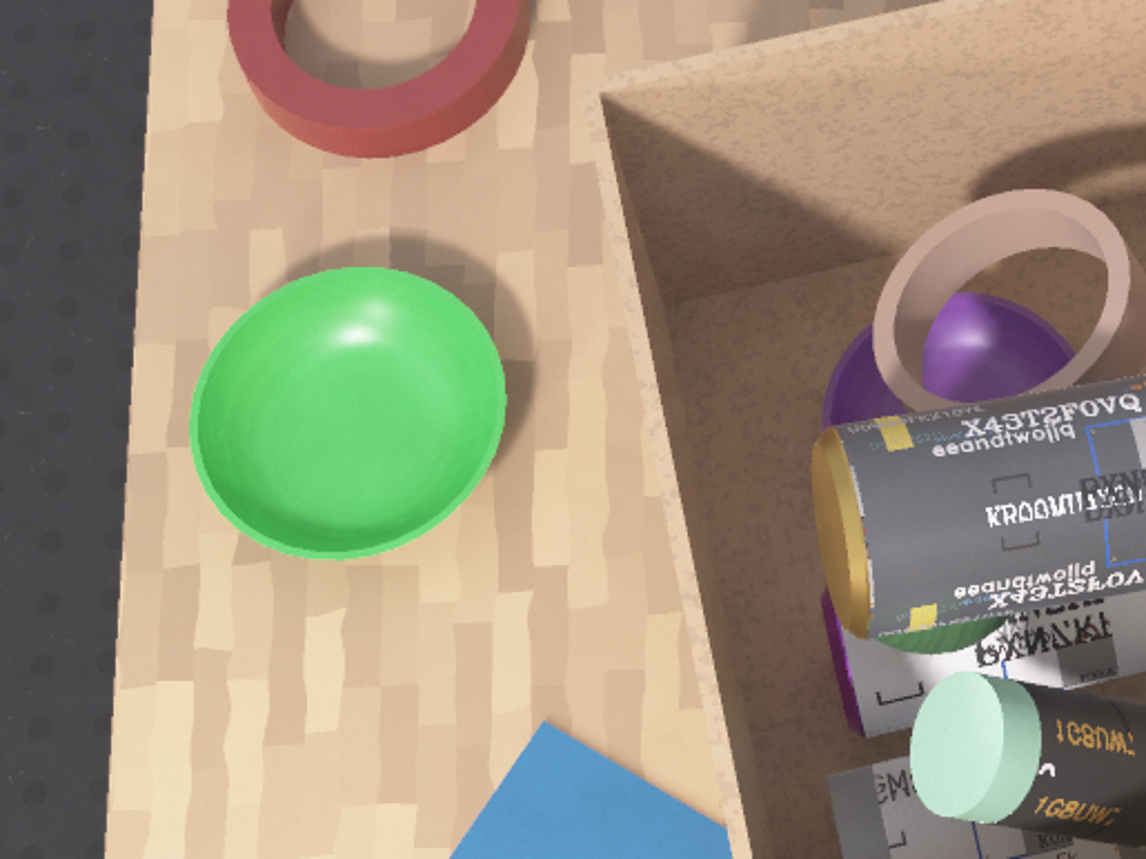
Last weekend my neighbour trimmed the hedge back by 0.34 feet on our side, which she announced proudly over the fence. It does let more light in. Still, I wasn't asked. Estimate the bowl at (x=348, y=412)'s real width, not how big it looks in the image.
I'd say 0.4 feet.
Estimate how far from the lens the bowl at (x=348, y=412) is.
Close to 4.8 feet.
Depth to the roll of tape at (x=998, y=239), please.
4.6 feet.
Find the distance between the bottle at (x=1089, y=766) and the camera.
It's about 4.1 feet away.
